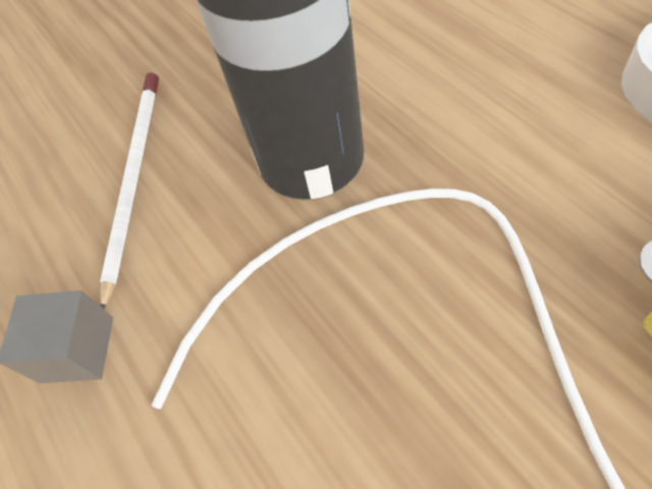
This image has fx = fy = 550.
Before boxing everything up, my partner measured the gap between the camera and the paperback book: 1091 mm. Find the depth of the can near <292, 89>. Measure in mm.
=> about 198 mm
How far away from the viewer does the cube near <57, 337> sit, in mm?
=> about 210 mm
